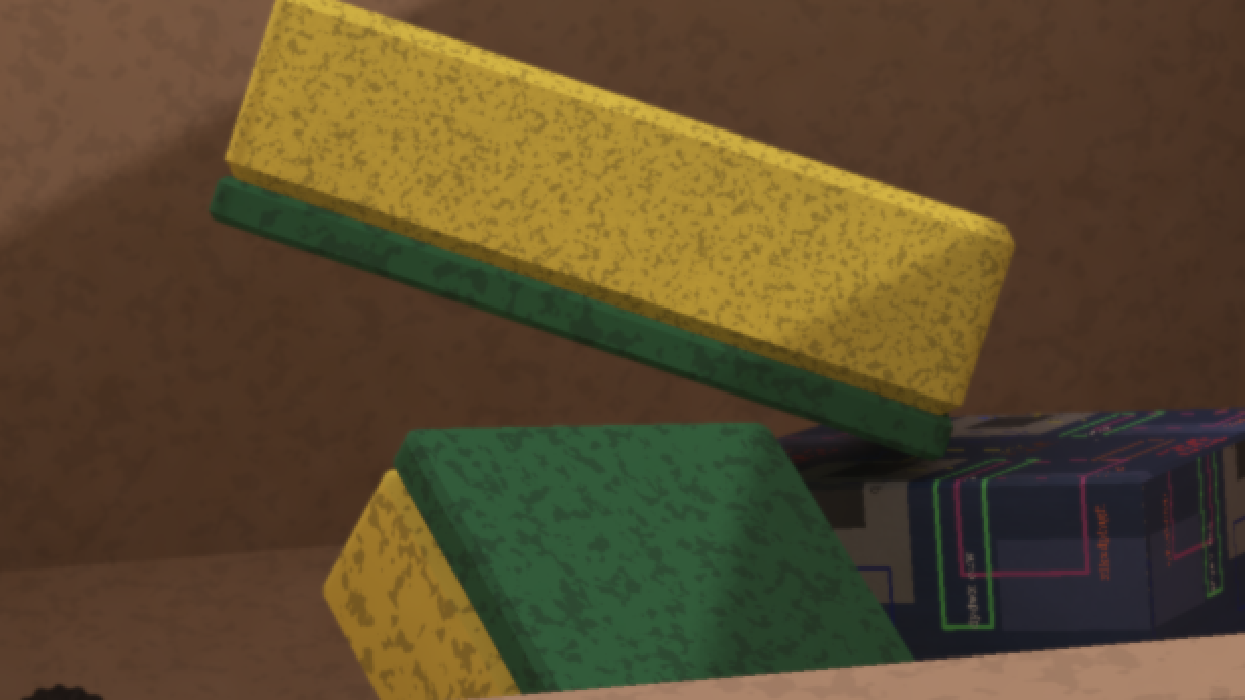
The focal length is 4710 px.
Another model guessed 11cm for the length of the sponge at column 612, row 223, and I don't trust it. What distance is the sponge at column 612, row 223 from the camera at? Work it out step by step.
Actual size ≈ 10.0 cm
Endpoints: (243, 99), (980, 347)
Size in the image = √((980 - 243)² + (347 - 99)²) = 778 px
Depth = focal length · actual size / size in the image = 4710 · 10.0 / 778 = 60.5 cm
